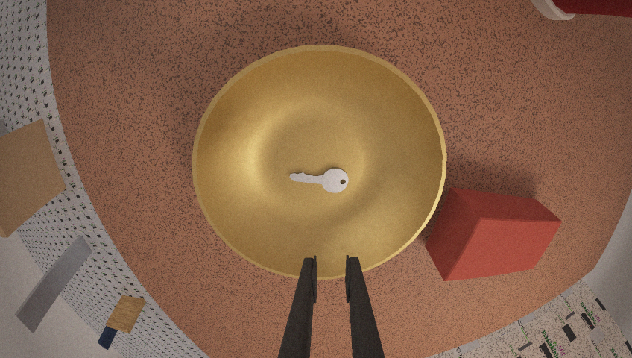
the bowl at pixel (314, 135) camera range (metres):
0.158
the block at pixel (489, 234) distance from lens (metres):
0.147
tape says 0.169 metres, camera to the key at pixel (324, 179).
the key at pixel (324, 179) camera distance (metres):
0.169
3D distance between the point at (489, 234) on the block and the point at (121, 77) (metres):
0.311
